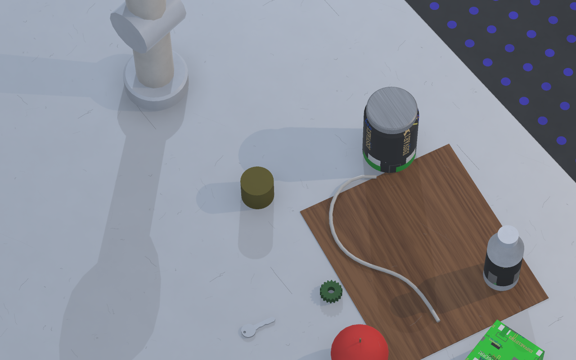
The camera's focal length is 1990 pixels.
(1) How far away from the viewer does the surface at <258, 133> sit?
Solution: 3.05 m.
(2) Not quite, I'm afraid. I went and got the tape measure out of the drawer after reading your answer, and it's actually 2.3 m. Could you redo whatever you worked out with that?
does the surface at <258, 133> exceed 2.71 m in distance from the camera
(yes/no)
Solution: No.
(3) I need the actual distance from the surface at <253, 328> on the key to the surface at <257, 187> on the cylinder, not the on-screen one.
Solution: 0.16 m.
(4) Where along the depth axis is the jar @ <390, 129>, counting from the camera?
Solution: 2.19 m.
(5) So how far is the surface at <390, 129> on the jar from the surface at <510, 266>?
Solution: 0.2 m.
